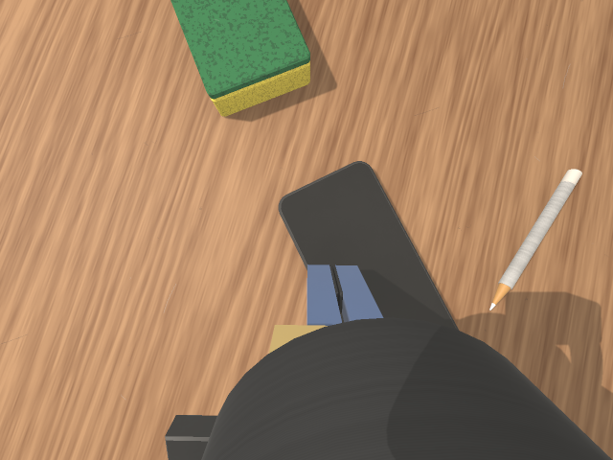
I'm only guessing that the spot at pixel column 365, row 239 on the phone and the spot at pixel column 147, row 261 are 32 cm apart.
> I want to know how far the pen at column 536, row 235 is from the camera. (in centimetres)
17.6 centimetres
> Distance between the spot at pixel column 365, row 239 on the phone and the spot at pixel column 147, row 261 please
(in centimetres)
15.2 centimetres
